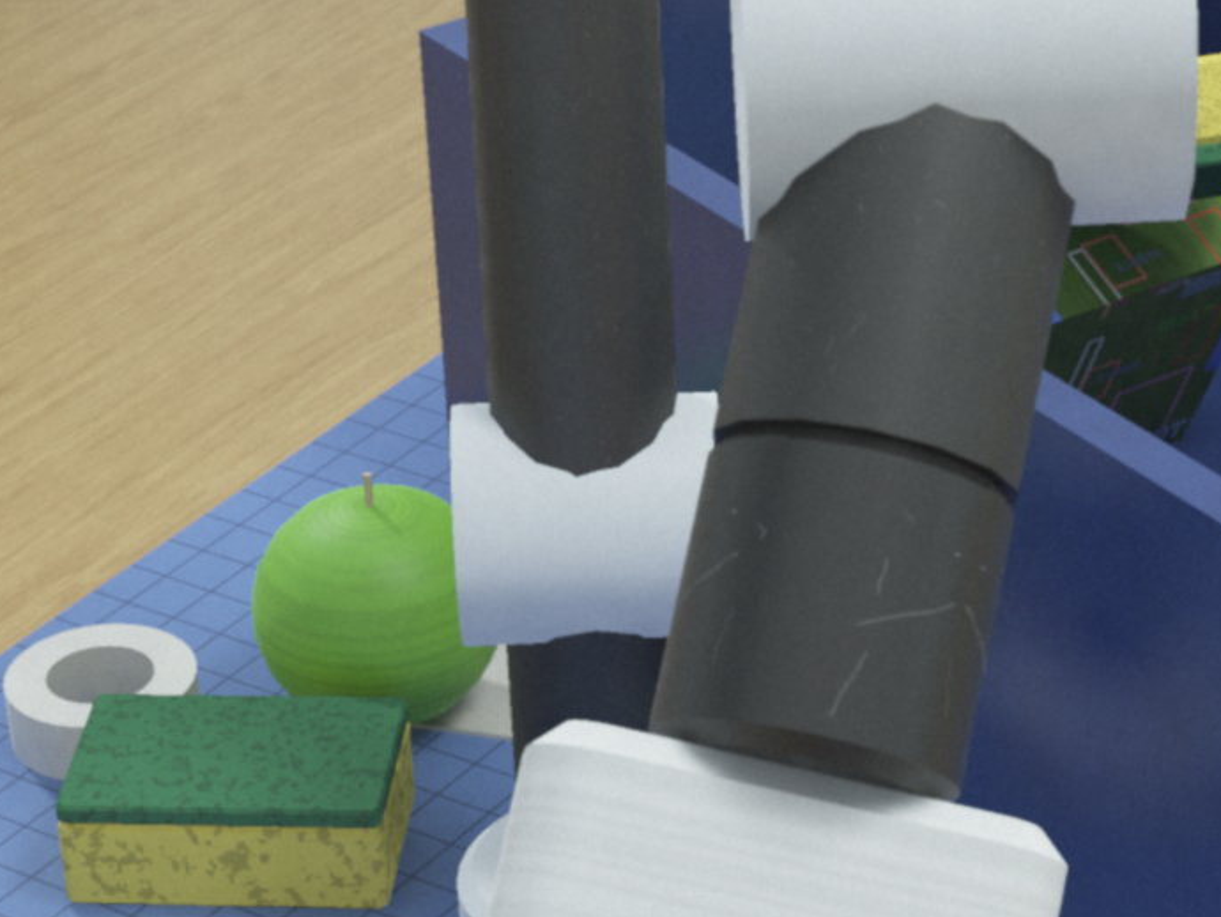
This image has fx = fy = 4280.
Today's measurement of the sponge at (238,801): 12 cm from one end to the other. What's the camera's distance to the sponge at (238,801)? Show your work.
Physical span: about 12.0 cm, as given
Edge pixels: (59, 797), (411, 804)
Span in pixels = sqrt((411 - 59)^2 + (804 - 797)^2) = 352 px
Distance = focal length * physical span / span in pixels = 4280 * 12.0 / 352 = 145.9 cm
